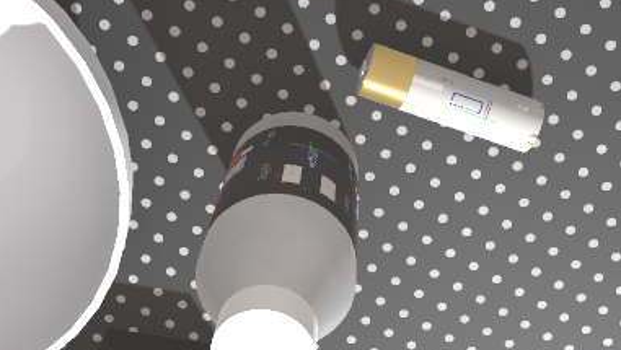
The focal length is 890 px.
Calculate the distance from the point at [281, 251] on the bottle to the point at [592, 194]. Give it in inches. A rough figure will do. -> The segment joining the point at [281, 251] on the bottle and the point at [592, 194] has a length of 6 in.
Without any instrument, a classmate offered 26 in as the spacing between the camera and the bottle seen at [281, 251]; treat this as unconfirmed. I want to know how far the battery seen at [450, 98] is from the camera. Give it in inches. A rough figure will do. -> The battery seen at [450, 98] sits 13 in from the camera.
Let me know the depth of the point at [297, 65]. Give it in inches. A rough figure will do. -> The camera sees the point at [297, 65] at a depth of 14 in.
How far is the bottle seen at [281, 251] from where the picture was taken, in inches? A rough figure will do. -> The camera depth at the bottle seen at [281, 251] is 11 in.
